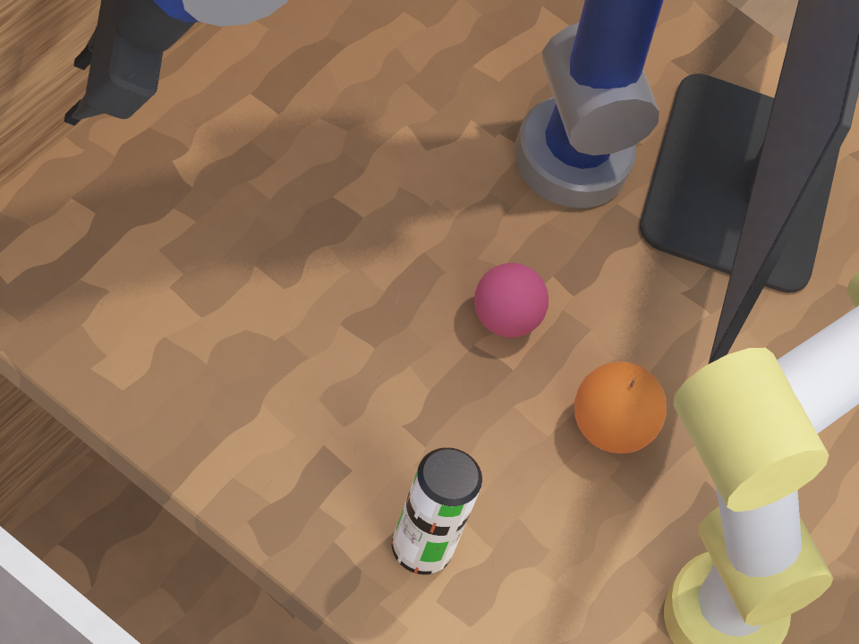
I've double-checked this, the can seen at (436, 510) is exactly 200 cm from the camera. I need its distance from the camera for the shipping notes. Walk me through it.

Depth ≈ 200.0 cm (as stated)
No estimate is needed, so the answer is 200.0 cm.
